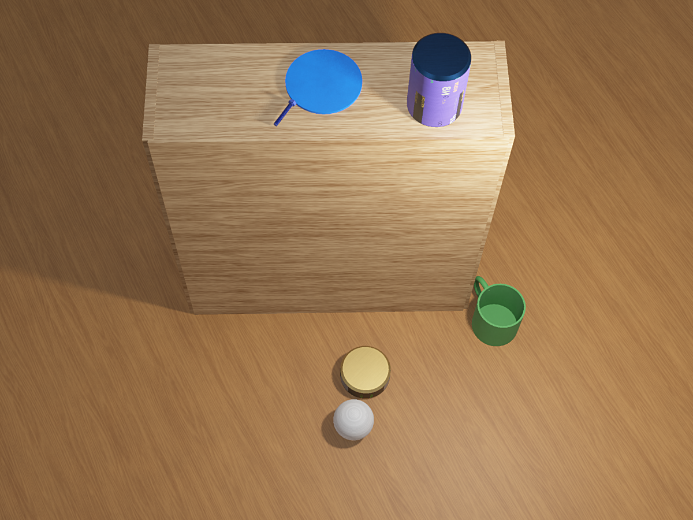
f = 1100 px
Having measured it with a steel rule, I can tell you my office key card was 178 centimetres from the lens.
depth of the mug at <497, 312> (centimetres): 192
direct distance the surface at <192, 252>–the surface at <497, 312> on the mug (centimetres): 56
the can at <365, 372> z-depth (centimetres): 183
